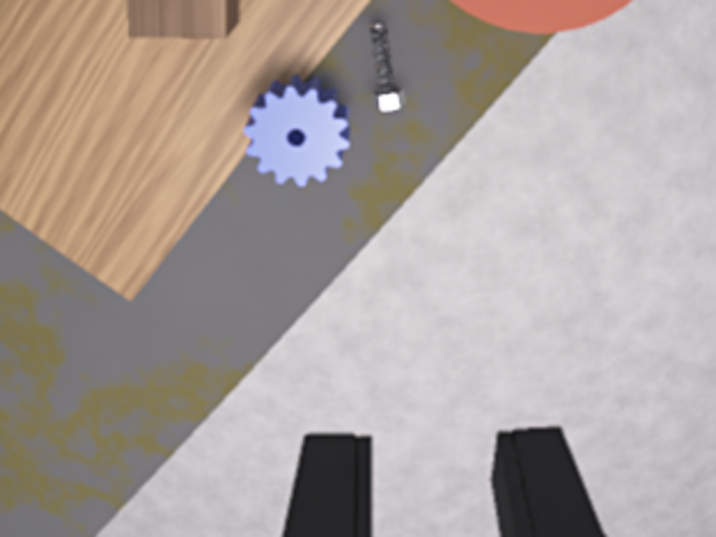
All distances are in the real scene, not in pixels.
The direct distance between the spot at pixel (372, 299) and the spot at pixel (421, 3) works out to 1.155 m.
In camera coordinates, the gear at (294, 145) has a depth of 0.332 m.
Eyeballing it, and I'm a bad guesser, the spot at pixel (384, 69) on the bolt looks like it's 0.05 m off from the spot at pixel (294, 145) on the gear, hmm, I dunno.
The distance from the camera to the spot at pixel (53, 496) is 0.487 m.
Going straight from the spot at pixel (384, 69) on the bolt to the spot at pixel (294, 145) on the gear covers 0.052 m.
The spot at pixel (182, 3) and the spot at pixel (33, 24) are 0.093 m apart.
